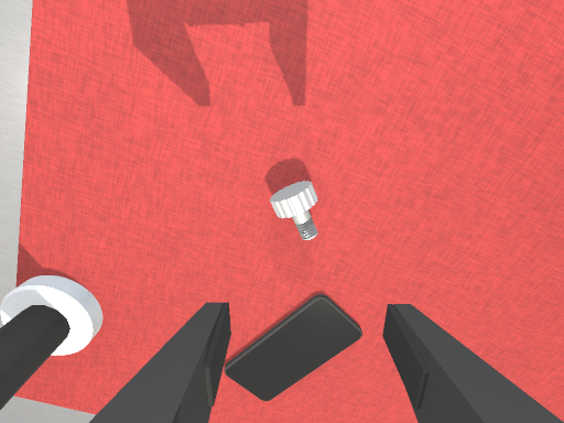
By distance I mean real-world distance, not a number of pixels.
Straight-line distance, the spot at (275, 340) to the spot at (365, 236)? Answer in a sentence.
Between the spot at (275, 340) and the spot at (365, 236), the distance is 15.2 cm.
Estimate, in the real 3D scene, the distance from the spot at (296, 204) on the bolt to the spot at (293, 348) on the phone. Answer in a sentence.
Between the spot at (296, 204) on the bolt and the spot at (293, 348) on the phone, the distance is 18.3 cm.
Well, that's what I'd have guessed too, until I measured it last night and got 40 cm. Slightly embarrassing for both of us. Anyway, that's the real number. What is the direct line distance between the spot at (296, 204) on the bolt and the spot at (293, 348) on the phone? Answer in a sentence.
The Euclidean distance from the spot at (296, 204) on the bolt to the spot at (293, 348) on the phone measures 40 cm.
